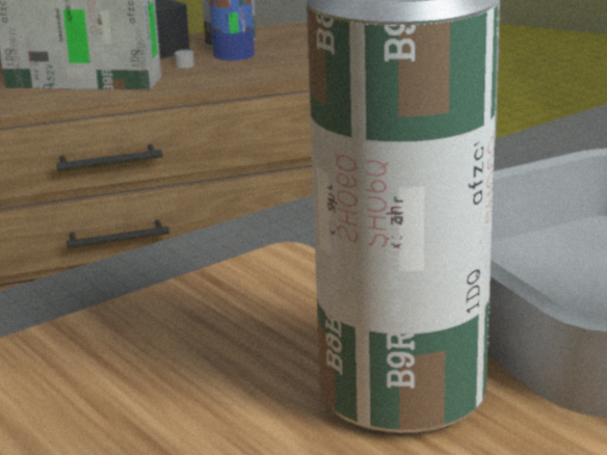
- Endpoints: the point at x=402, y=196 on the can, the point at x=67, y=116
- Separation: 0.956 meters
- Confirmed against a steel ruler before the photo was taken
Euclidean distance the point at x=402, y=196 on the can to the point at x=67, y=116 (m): 0.956
